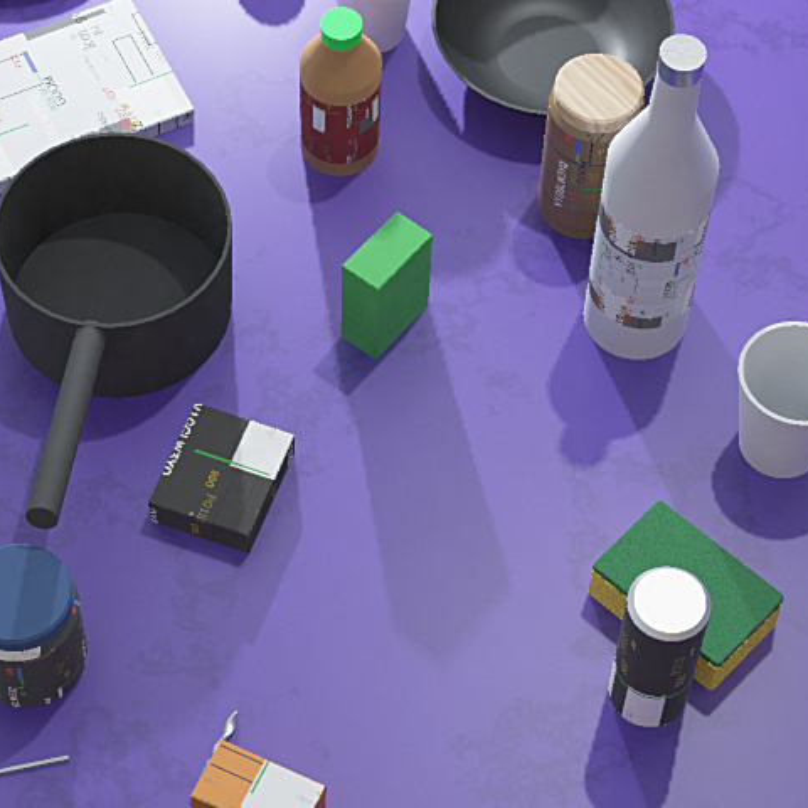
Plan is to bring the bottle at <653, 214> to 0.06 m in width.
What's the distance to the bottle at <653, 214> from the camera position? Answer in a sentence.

Measured from the camera, the bottle at <653, 214> is 1.78 m away.

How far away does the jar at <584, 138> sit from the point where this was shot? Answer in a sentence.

The depth at the jar at <584, 138> is 1.89 m.

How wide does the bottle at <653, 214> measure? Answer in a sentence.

Measured across, the bottle at <653, 214> comes to 0.07 m.

